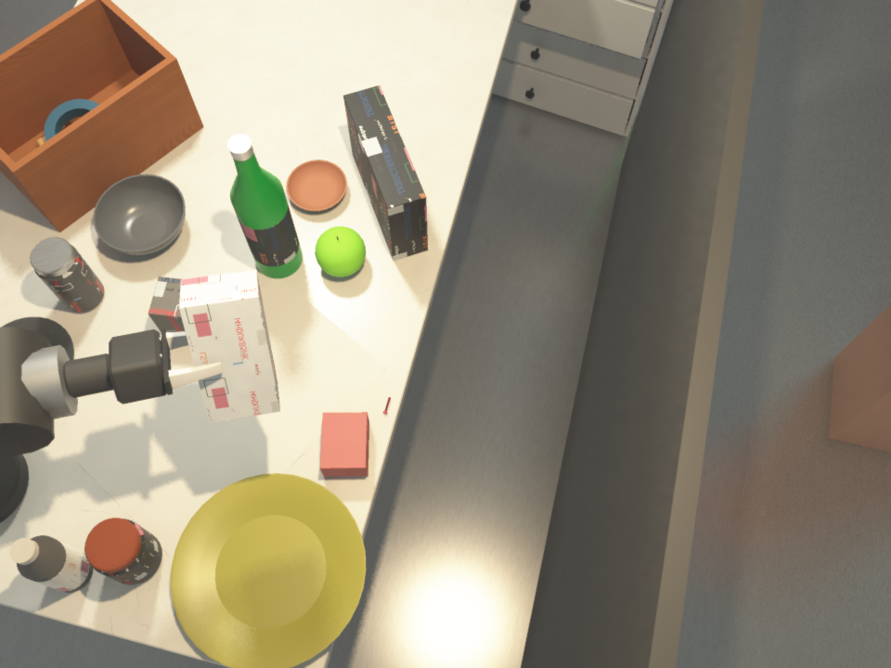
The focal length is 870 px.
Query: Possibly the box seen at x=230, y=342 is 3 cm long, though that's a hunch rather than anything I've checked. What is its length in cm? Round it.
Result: 18 cm.
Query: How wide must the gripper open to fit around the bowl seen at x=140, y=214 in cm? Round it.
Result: 14 cm.
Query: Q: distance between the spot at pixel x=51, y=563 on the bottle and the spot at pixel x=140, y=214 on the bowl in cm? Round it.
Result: 59 cm.
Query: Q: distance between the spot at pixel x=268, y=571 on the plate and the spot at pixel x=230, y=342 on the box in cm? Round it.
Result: 38 cm.
